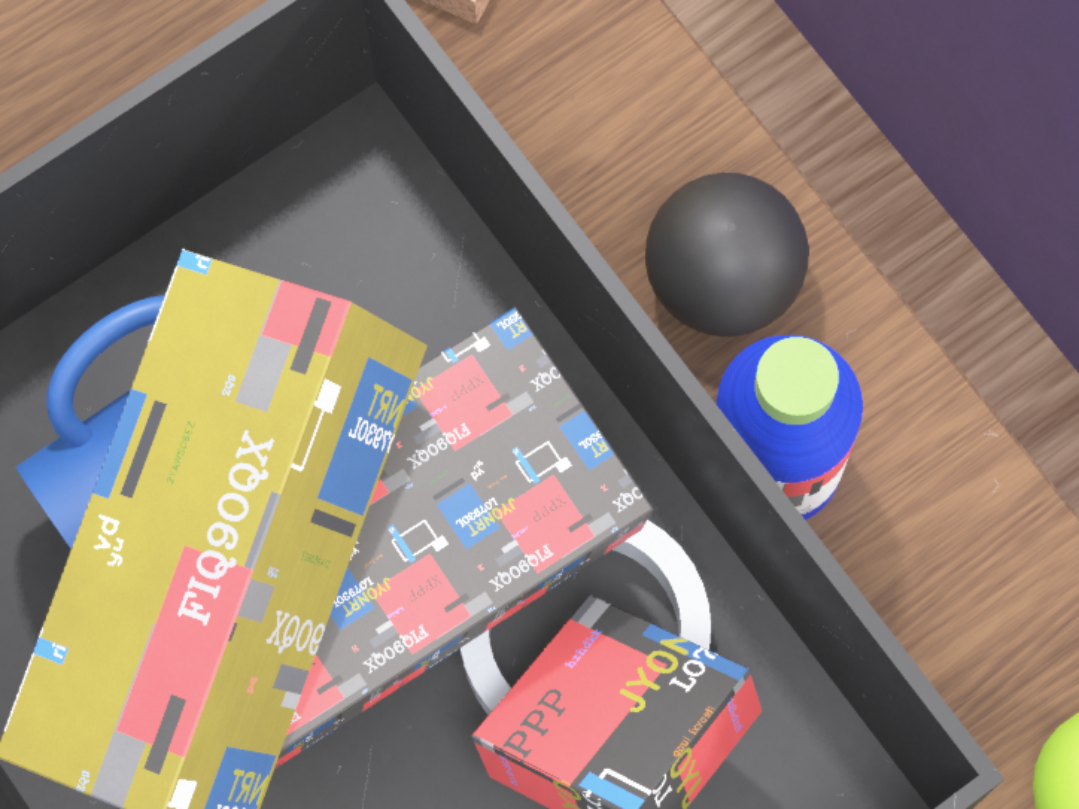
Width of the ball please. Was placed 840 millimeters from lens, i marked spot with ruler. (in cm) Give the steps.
Distance from the camera = 84.0 cm (your figure)
Opposite edges: (646, 254), (808, 254)
Apparent span = 808 - 646 = 162 px
Focal length ≈ 2690 px
True span = distance from the camera * apparent span / focal length = 84.0 * 162 / 2690 = 5.1 cm
